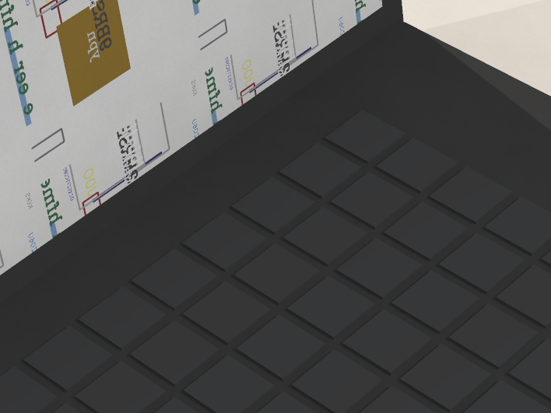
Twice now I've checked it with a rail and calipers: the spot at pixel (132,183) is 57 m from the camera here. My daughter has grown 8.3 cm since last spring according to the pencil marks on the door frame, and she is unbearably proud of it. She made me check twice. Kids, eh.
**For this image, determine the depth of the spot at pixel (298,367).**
52.7 cm

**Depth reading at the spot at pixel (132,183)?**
Roughly 57.1 cm. The 57 m figure must have the wrong number or unit.

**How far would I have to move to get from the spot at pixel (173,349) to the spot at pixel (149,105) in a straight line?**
7.1 cm

